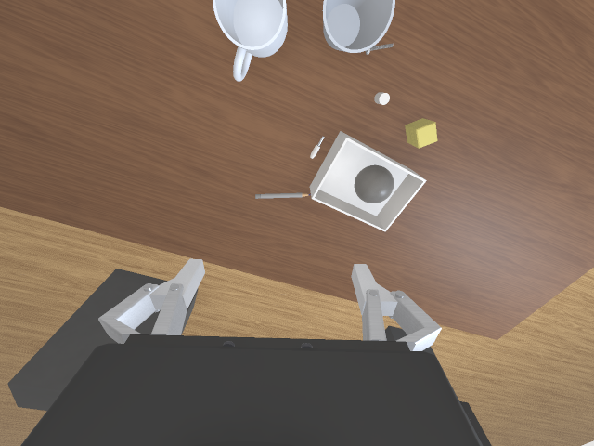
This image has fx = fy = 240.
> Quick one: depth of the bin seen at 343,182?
45 cm
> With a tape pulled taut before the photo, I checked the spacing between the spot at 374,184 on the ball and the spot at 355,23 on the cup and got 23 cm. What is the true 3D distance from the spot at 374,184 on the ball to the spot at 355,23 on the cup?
23 cm
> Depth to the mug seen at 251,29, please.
33.7 cm
